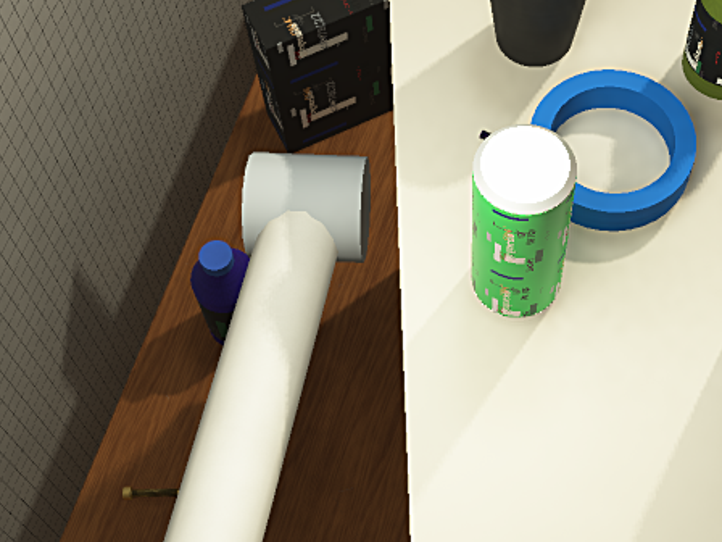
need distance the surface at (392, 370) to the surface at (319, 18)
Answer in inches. 13.6 in
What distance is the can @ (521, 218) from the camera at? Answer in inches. 26.4 in
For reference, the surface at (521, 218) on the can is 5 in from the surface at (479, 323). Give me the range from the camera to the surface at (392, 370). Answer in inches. 52 in
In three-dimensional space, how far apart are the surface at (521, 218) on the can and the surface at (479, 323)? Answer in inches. 5 in
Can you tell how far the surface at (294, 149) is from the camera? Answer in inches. 56.3 in
